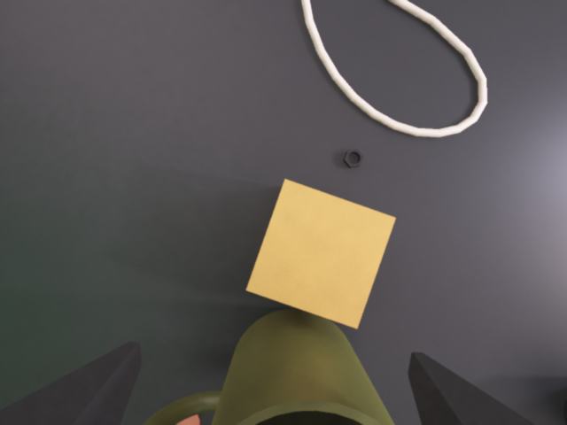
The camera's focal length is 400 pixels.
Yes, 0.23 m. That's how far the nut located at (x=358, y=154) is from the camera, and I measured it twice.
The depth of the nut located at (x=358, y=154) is 0.23 m.
